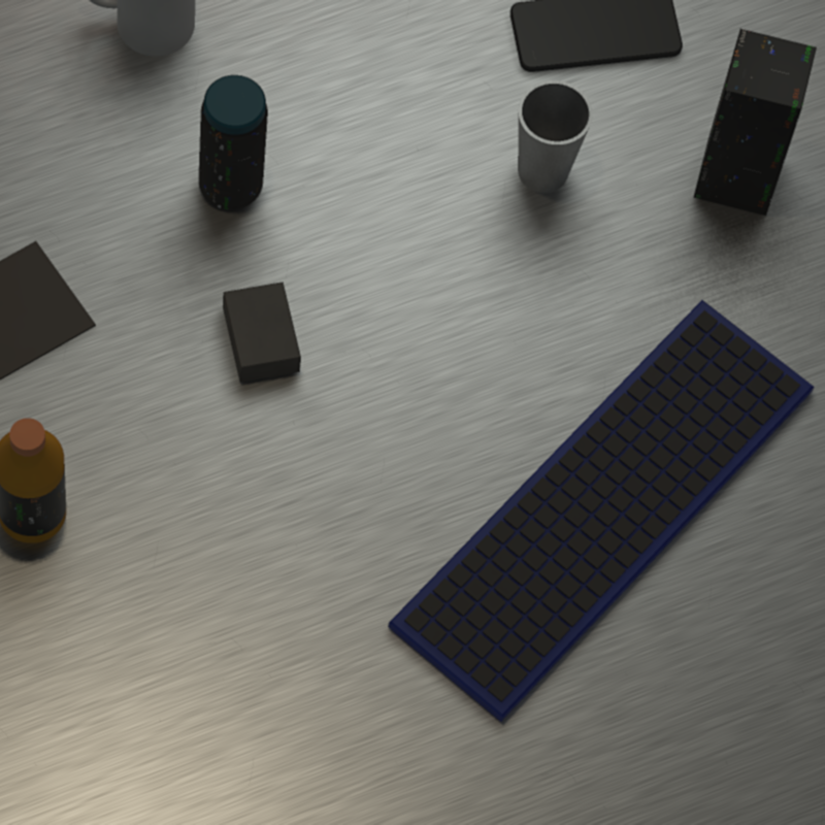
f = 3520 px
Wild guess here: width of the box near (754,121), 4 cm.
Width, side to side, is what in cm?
7
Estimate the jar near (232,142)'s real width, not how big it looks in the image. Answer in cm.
6
